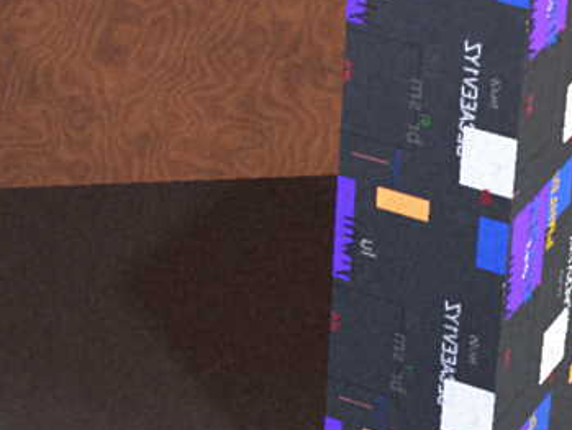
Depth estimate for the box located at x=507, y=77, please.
The camera is 19.9 in from the box located at x=507, y=77.
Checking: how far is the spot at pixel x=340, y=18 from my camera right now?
31.3 in, roughly.
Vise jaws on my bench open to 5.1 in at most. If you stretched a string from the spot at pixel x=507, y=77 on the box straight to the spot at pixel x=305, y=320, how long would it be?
6.1 in or so.
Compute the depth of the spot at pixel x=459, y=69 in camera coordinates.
Looks like 20.1 in.
